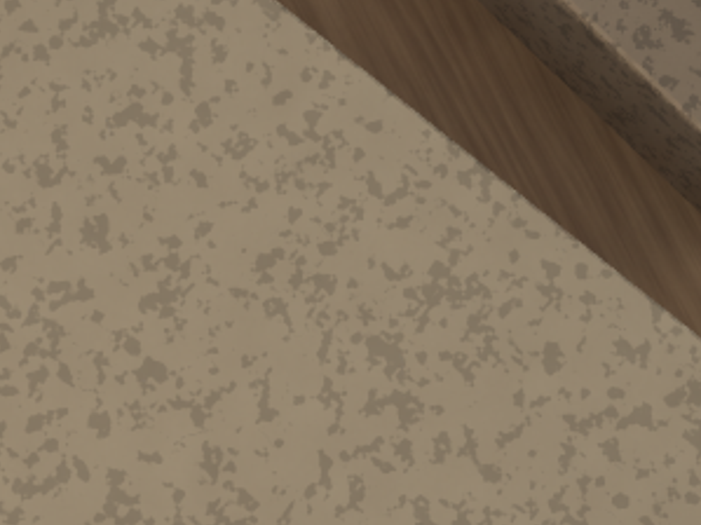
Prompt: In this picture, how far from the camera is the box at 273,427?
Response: 23.2 centimeters

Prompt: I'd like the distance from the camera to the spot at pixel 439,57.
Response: 30 centimeters

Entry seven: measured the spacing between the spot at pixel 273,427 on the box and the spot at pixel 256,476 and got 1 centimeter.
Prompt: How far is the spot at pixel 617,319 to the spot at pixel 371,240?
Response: 5.2 centimeters

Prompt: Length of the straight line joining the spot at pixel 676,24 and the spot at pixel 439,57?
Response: 6.8 centimeters

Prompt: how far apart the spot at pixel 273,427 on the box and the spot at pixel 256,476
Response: 1 centimeter

